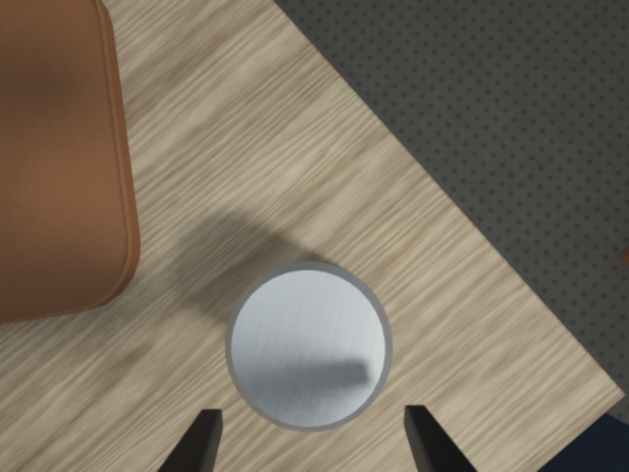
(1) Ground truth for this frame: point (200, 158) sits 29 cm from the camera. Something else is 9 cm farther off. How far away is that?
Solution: 38 cm.
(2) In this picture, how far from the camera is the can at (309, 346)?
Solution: 17 cm.
